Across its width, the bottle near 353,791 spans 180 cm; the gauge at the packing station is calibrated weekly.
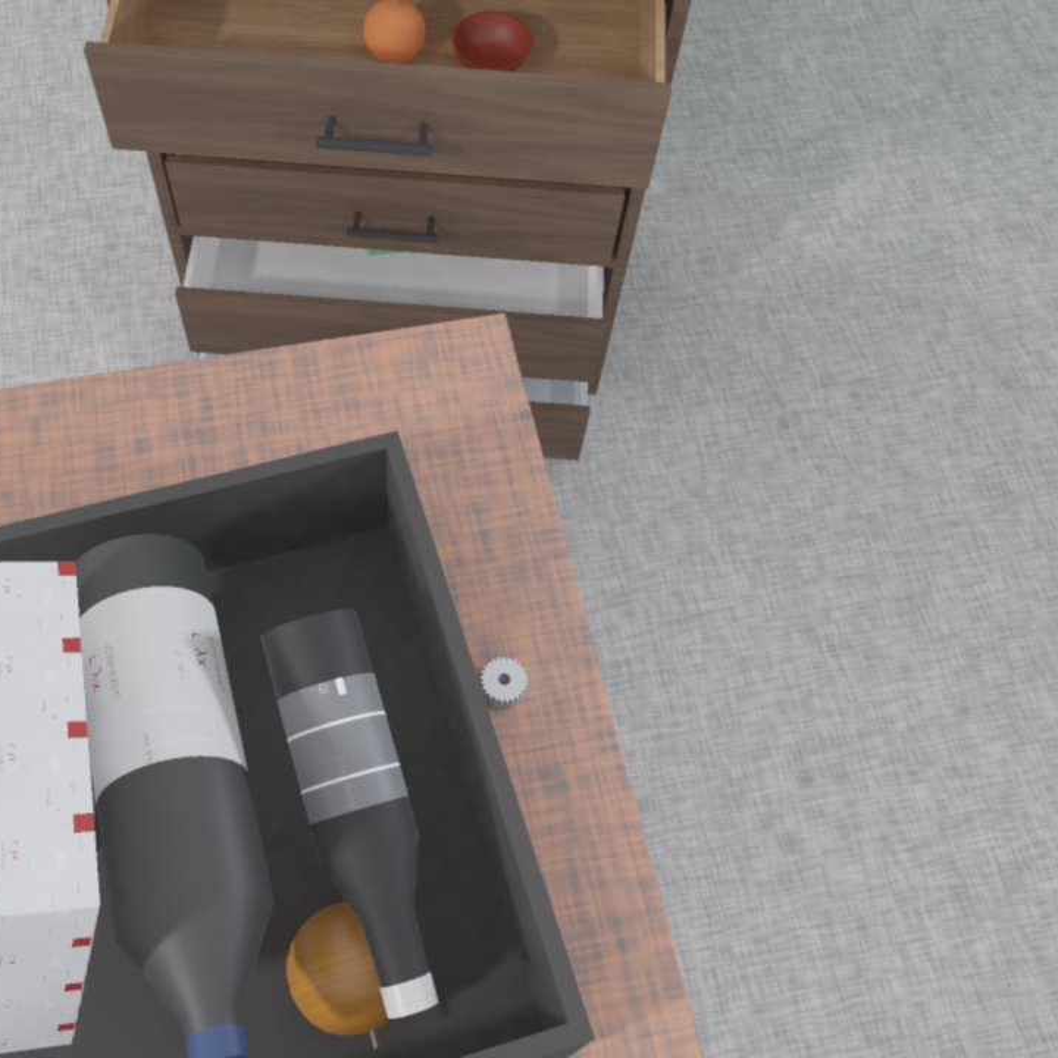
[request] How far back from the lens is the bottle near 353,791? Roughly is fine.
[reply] Depth: 72 cm.
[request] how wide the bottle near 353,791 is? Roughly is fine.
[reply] That 180 cm doesn't fit this picture. I'd estimate 6 cm.
